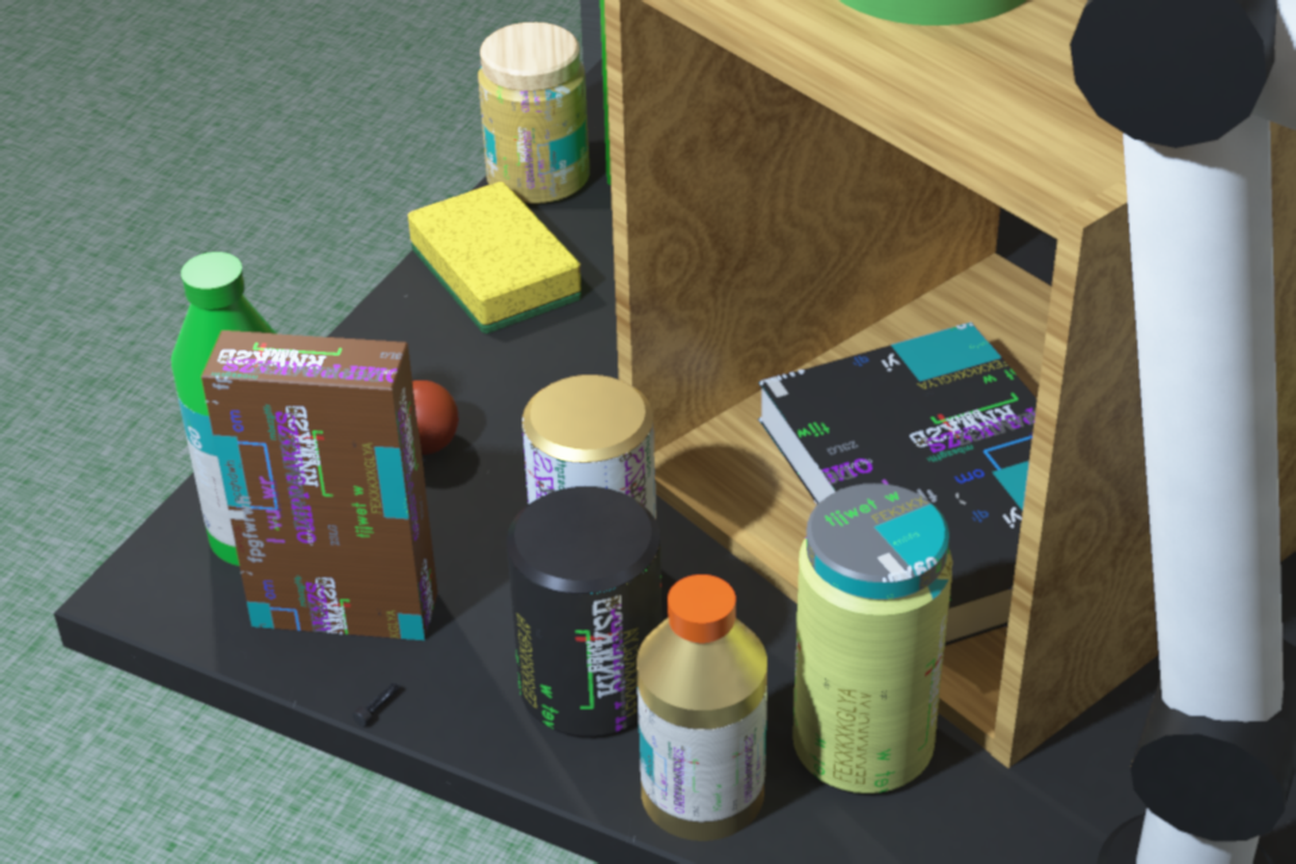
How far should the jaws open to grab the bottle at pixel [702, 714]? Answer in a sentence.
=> The width across the bottle at pixel [702, 714] works out to 58 mm.
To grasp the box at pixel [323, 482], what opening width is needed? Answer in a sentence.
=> The width across the box at pixel [323, 482] works out to 100 mm.
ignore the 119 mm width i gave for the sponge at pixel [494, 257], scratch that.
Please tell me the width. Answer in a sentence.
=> Edge to edge, the sponge at pixel [494, 257] spans 76 mm.
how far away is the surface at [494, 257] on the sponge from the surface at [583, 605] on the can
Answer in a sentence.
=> A string stretched from the surface at [583, 605] on the can to the surface at [494, 257] on the sponge would measure 383 mm.
